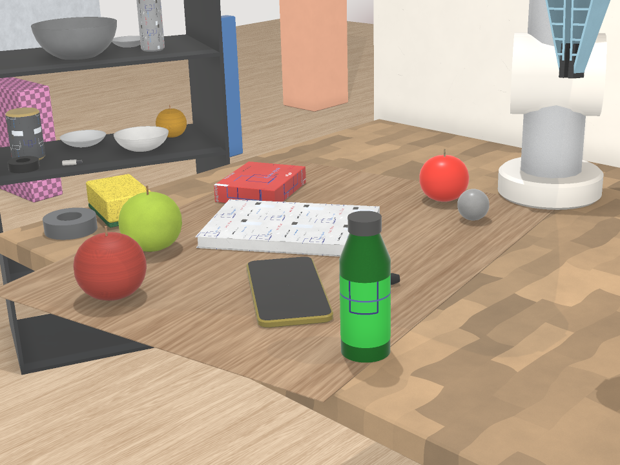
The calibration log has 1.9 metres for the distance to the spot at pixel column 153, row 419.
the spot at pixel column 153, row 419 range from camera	1.9 metres
